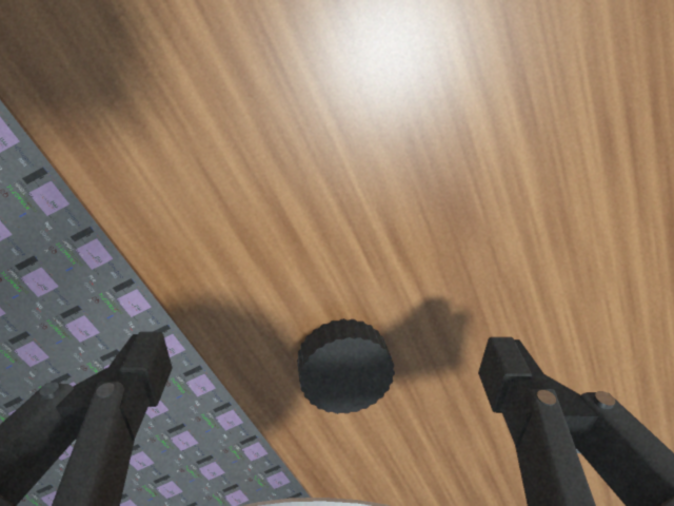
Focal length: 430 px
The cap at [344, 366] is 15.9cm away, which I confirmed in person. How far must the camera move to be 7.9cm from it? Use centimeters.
8
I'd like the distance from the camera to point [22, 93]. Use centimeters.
11.7
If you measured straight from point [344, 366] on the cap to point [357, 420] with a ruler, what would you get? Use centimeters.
4.3
